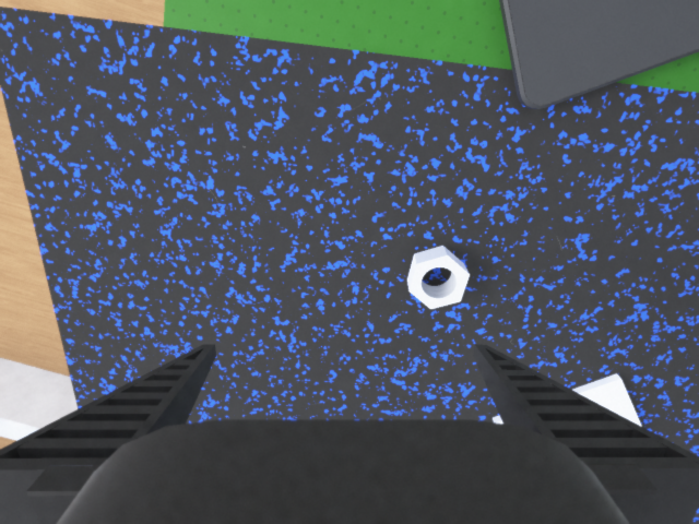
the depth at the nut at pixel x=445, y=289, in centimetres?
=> ~22.8 cm.
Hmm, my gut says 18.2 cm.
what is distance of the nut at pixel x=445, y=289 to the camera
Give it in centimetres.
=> ~22.8 cm.
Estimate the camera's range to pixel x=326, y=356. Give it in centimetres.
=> ~26.6 cm.
